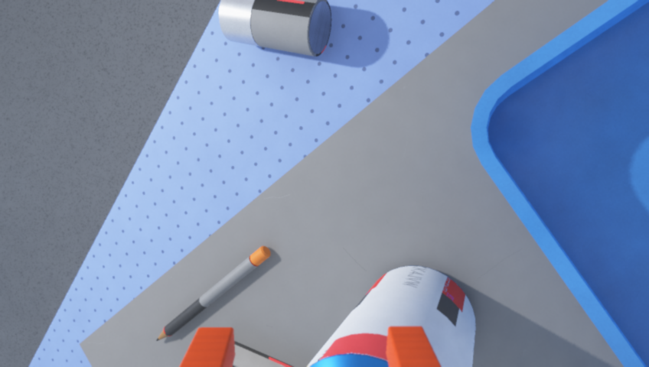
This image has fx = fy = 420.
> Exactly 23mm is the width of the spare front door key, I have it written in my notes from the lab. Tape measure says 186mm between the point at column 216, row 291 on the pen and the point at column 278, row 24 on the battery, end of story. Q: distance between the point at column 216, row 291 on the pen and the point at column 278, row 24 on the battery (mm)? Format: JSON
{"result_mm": 186}
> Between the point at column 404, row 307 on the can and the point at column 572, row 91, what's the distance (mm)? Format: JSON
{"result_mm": 138}
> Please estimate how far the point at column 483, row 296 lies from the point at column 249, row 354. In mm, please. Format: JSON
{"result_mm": 166}
